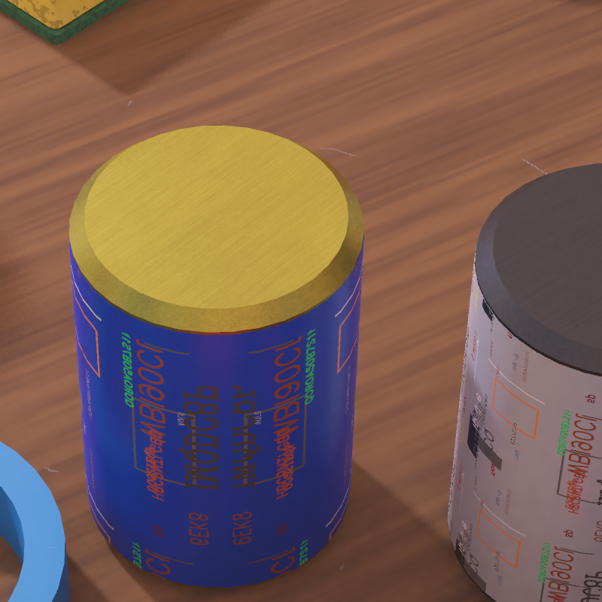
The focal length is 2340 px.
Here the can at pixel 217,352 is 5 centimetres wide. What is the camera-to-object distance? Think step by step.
Physical size = 5.0 cm (your figure)
Opposite edges: (77, 357), (357, 357)
Size in the image = 357 − 77 = 280 px
Depth = focal length × physical size ÷ size in the image = 2340 × 5.0 ÷ 280 = 41.8 cm
